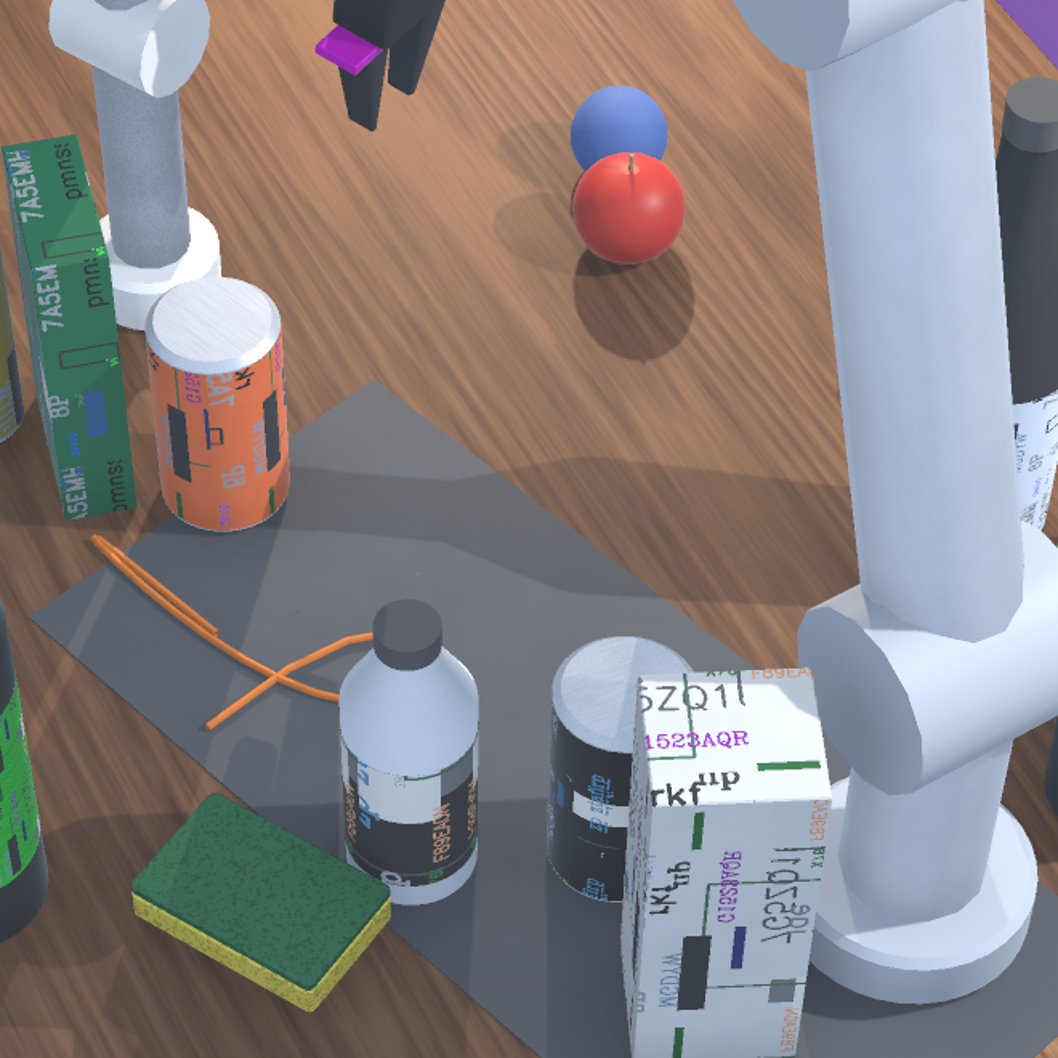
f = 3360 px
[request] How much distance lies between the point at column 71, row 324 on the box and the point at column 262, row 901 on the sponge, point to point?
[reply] I get 0.3 metres.
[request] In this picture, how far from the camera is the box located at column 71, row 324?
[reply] Roughly 1.61 metres.
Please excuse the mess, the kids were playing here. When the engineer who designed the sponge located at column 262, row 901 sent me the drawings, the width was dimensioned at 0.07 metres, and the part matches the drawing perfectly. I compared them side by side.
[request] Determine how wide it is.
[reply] 0.07 metres
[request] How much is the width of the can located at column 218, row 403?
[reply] 0.06 metres wide.
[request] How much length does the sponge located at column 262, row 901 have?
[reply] 0.11 metres.
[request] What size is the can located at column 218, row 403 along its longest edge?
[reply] 0.13 metres.
